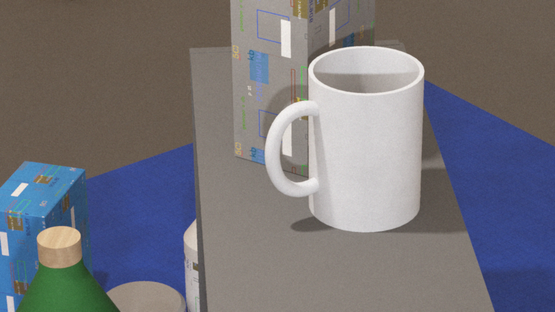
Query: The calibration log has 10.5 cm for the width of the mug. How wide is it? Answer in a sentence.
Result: Measured across, the mug comes to 10.5 cm.
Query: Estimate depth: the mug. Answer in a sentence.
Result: The camera sees the mug at a depth of 110.3 cm.
